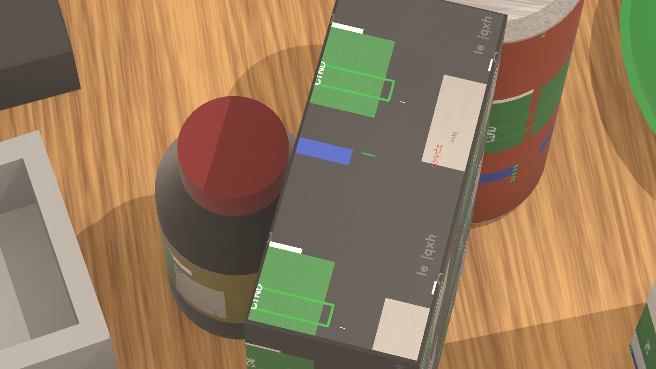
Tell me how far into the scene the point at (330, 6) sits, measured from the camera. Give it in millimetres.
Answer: Roughly 741 mm.
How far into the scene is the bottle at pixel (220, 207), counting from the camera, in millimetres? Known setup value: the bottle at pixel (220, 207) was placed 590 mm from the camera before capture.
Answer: 590 mm.
